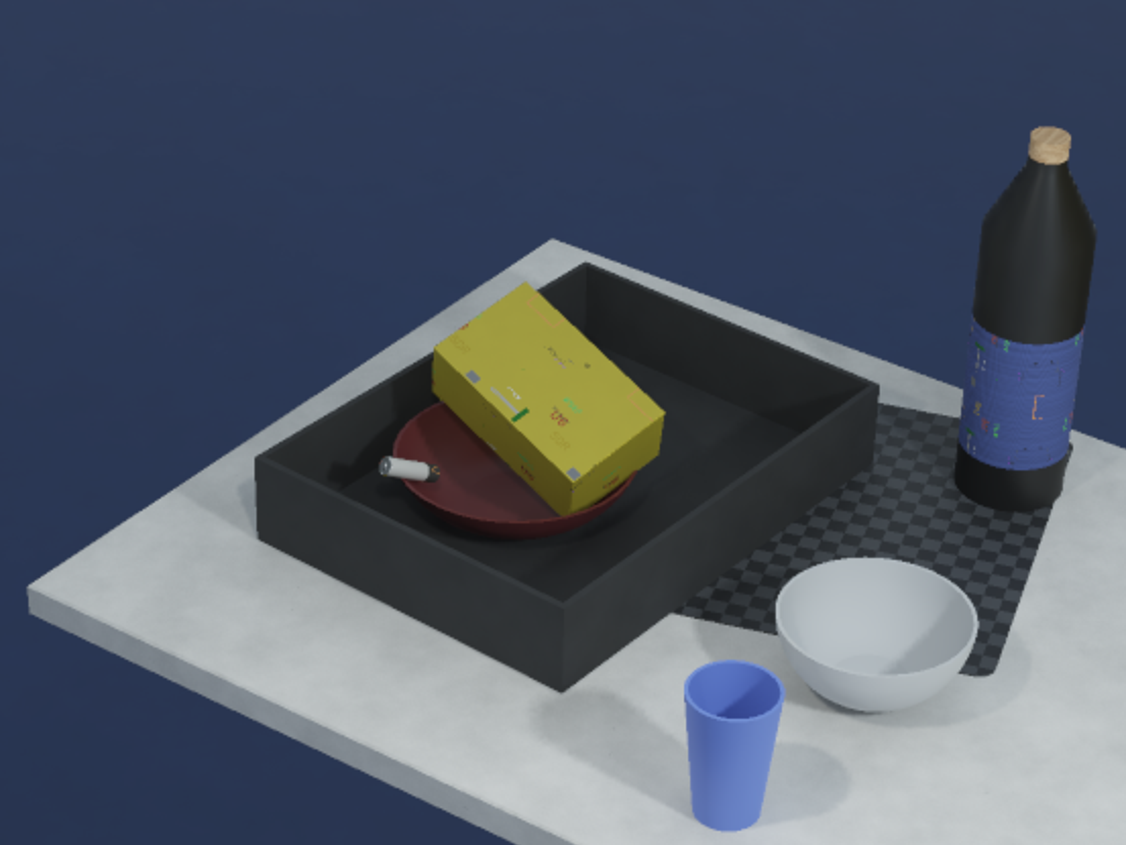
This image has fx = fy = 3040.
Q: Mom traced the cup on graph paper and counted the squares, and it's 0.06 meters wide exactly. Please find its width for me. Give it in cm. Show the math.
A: Actual size ≈ 6.0 cm, as given
So the width is 6.0 cm.
